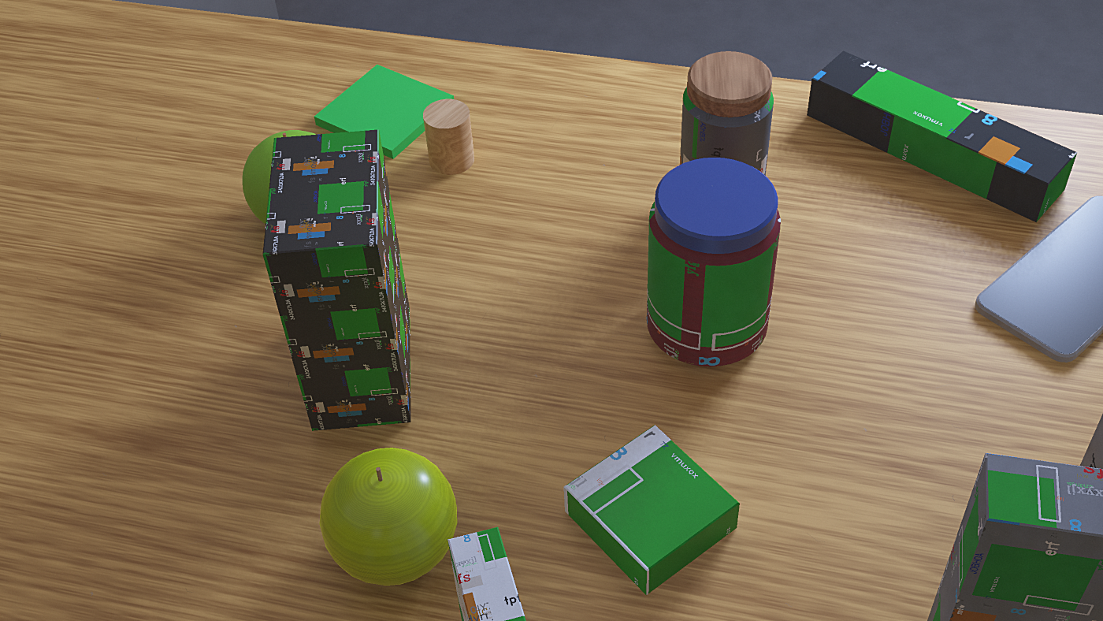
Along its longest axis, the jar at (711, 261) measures 13.7 cm.
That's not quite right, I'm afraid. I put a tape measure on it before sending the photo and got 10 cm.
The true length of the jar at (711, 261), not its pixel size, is 10 cm.
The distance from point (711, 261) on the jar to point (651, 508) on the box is 11.3 cm.
